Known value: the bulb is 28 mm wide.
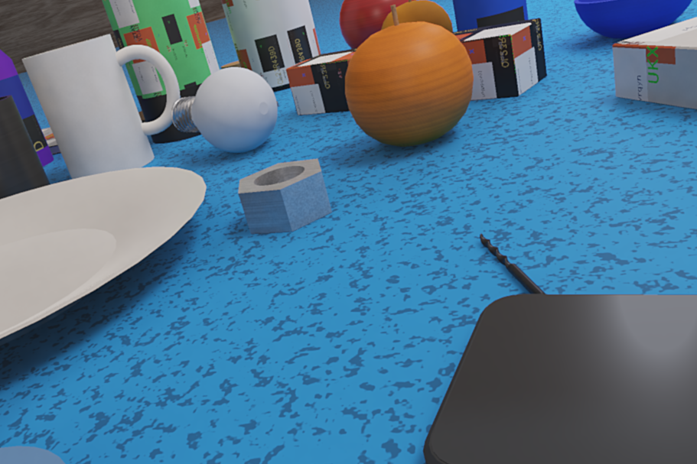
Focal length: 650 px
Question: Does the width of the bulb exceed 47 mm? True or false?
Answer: False.

